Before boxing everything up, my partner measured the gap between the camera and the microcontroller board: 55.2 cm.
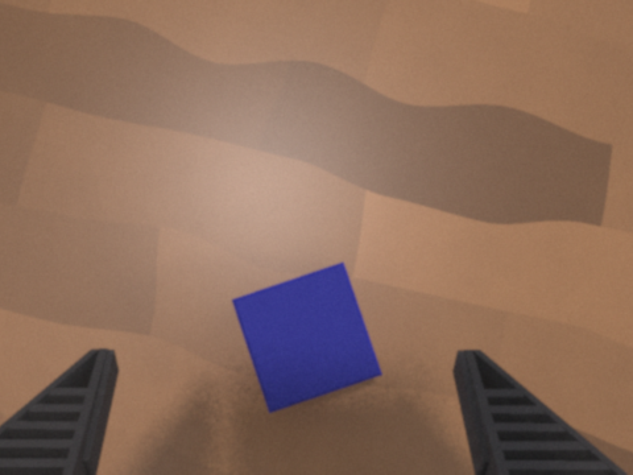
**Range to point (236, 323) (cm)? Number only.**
26.5

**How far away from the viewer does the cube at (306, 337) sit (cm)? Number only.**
22.8

